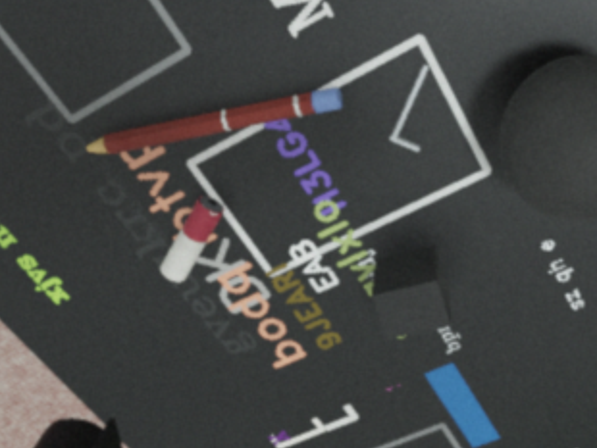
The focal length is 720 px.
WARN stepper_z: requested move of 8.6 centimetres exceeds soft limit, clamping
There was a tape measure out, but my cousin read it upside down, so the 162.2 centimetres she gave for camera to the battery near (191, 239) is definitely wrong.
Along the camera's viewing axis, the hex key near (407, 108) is 34.9 centimetres out.
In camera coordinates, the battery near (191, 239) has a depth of 38.8 centimetres.
